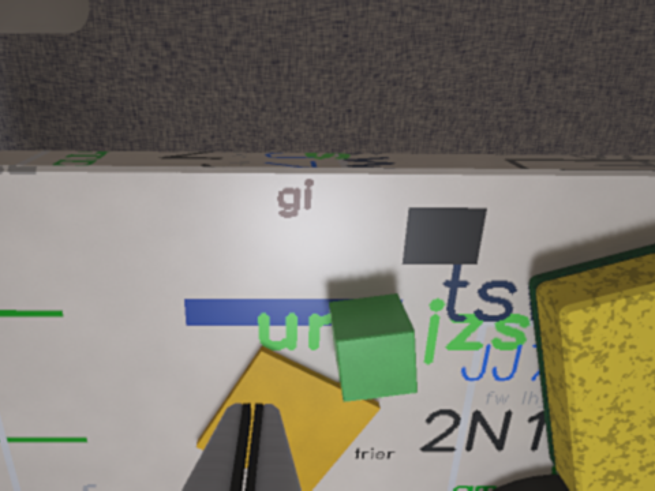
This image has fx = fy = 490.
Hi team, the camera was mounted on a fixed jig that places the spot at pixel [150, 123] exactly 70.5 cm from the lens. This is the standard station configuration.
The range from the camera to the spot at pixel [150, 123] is 70.5 cm.
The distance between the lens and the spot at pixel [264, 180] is 15.3 cm.
